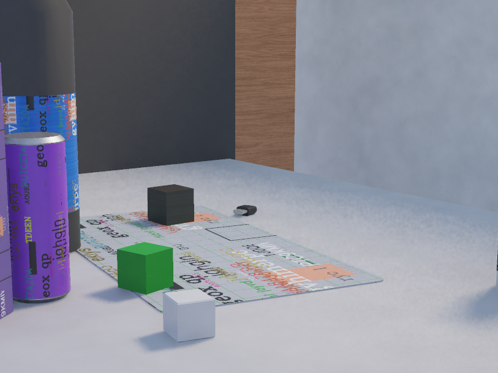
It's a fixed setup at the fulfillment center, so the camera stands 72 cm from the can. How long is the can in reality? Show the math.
Depth ≈ 72.0 cm, as given
Edge pixels: (34, 131), (43, 302)
Size in the image = sqrt((43 - 34)^2 + (302 - 131)^2) = 171 px
Focal length ≈ 900 px
Real size = depth * size in the image / focal length = 72.0 * 171 / 900 = 13.7 cm
